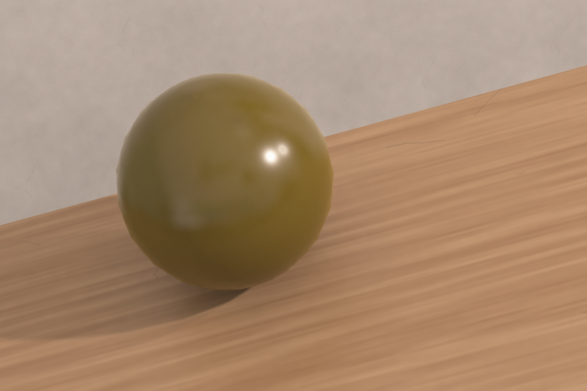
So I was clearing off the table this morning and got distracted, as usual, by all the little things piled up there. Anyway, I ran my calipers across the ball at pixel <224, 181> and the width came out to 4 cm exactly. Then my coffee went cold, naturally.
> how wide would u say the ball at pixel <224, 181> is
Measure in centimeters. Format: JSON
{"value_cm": 4}
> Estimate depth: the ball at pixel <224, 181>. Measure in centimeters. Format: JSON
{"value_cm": 26.5}
